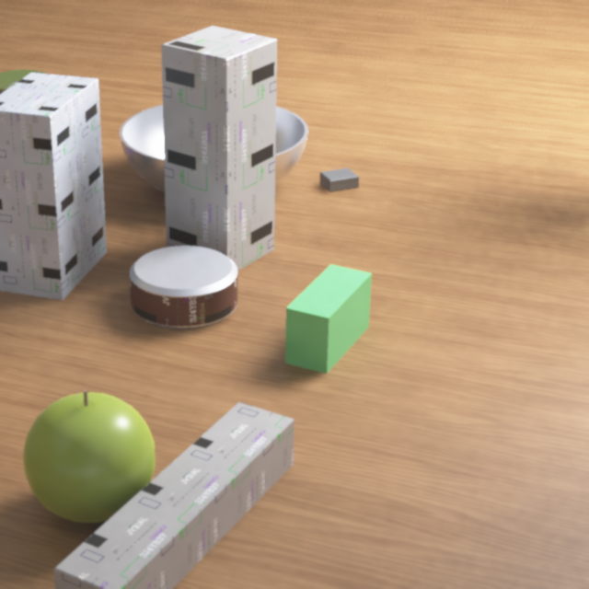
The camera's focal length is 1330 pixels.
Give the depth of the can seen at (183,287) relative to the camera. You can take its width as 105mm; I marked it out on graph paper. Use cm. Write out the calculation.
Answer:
Actual size ≈ 10.5 cm, as given
Endpoints: (130, 287), (236, 287)
Size in pixels = 236 - 130 = 106 px
Depth = focal length · actual size / size in pixels = 1330 · 10.5 / 106 = 131.7 cm
